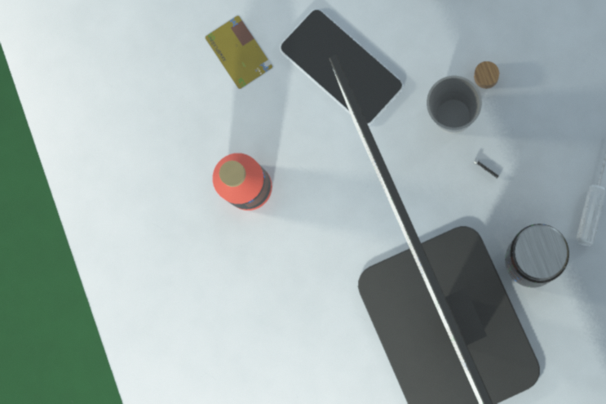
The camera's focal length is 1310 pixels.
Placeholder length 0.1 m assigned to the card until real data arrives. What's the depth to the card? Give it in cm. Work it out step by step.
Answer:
Physical span ~ 8.5 cm
Edges: (221, 25), (255, 77)
Span in pixels = sqrt((255 - 221)**2 + (77 - 25)**2) = 62 px
Distance = focal length * physical span / span in pixels = 1310 * 8.5 / 62 = 179.6 cm
